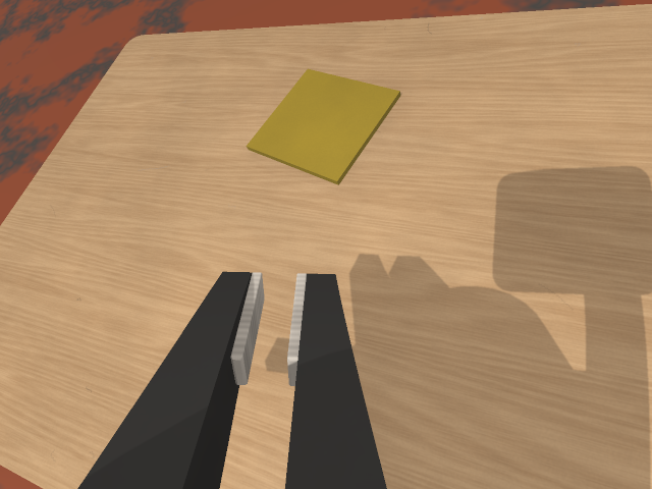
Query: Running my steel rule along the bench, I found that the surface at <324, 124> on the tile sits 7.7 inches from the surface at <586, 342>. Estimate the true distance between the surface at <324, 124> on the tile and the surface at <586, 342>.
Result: 7.7 inches.
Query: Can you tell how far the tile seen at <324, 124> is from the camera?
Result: Approximately 10.8 inches.
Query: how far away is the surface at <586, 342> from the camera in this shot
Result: Approximately 6.9 inches.
